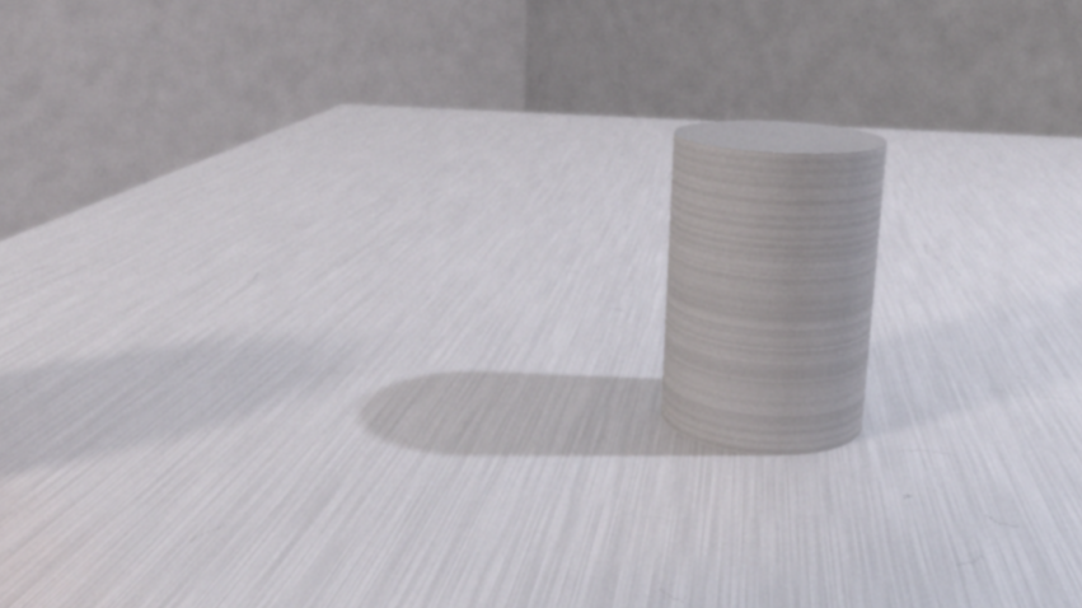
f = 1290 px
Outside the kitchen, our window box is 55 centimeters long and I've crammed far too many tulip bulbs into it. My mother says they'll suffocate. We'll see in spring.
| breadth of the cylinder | 4.6 centimeters. |
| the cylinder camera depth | 28.1 centimeters. |
